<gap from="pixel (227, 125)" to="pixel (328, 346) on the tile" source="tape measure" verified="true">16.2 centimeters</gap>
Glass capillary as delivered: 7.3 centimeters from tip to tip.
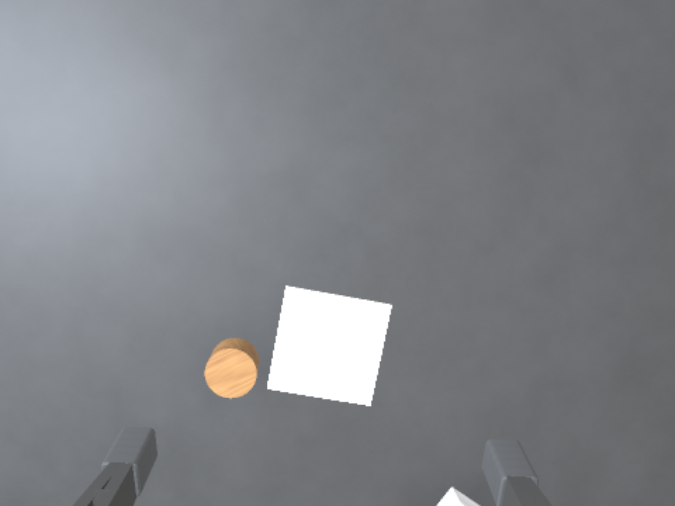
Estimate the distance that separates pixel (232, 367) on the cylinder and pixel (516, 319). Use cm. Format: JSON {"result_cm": 19.7}
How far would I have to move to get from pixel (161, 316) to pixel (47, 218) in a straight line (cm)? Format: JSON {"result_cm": 9.7}
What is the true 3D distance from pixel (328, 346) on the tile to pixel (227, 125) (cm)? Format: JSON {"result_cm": 16.2}
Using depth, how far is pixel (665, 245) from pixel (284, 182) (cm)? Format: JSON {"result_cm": 26.6}
